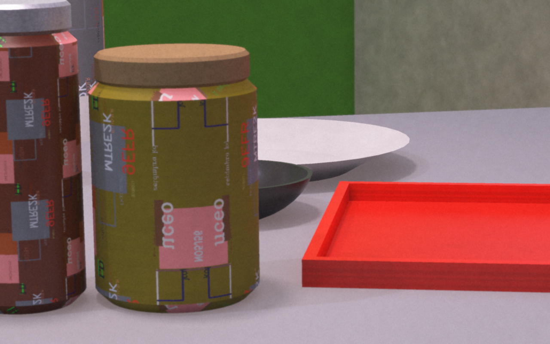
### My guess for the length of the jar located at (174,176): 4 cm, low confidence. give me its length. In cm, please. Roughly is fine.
~14 cm.

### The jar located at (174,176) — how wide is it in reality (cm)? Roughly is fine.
~8 cm.

